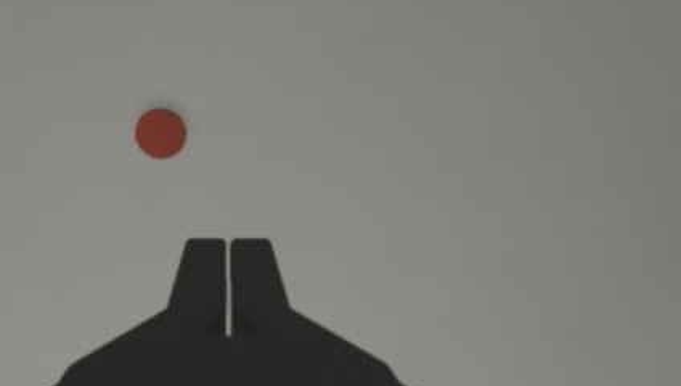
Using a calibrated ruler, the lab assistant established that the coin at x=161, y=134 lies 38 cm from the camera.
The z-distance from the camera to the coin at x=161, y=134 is 38 cm.
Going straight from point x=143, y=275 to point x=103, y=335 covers 4.7 cm.
